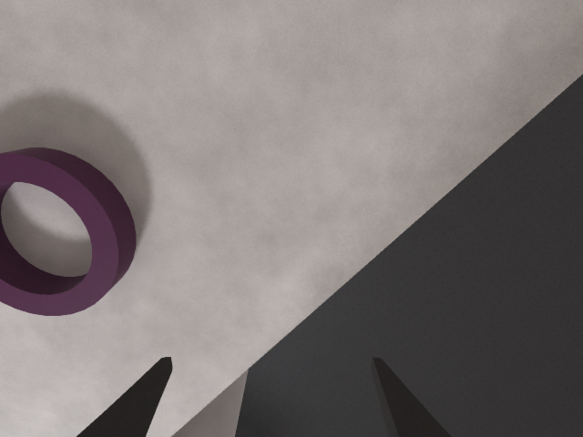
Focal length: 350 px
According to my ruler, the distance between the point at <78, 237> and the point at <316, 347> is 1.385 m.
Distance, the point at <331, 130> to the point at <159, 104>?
about 0.137 m

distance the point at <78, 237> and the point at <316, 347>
1.385 m

